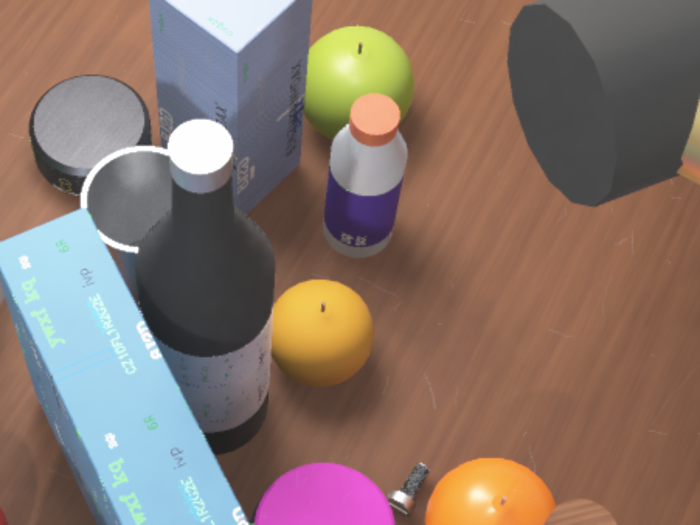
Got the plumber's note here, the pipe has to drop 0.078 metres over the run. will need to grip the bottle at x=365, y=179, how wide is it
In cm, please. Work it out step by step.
Distance ≈ 90.4 cm
Edges: (329, 169), (401, 182)
Span in pixels = √((401 − 329)² + (182 − 169)²) = 73 px
Focal length ≈ 1420 px
Real span = distance × span in pixels ÷ focal length = 90.4 × 73 ÷ 1420 = 4.6 cm
